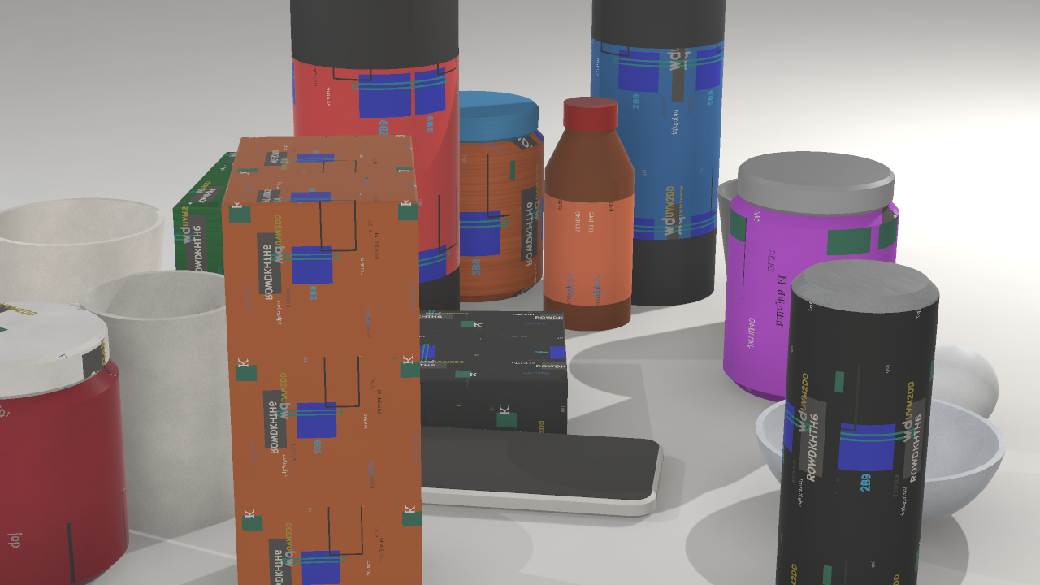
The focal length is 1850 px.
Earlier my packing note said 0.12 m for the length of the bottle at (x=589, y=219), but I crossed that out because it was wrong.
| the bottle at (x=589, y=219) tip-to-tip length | 0.13 m |
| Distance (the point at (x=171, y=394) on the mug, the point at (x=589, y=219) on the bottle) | 0.32 m |
